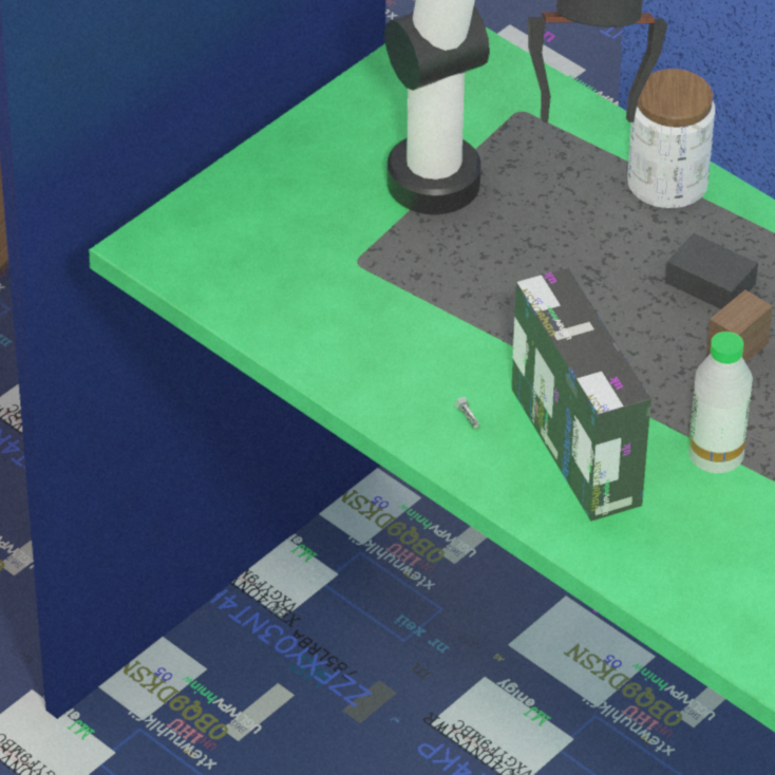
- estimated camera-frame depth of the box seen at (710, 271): 3.84 m
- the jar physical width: 0.08 m
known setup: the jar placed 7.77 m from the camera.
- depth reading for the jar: 7.77 m
